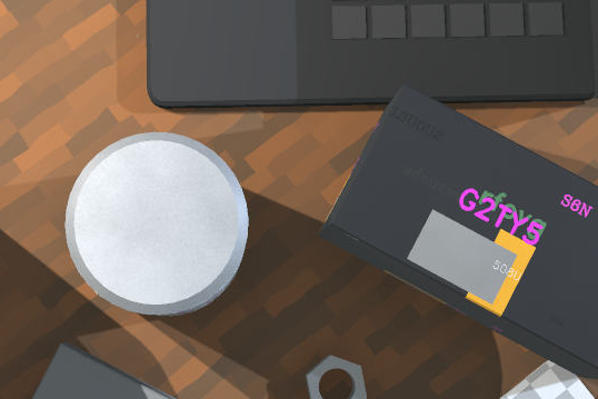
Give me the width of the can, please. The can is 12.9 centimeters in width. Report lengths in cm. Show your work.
Physical span ≈ 12.9 cm (as stated)
There's nothing to calculate: the width is 12.9 cm.
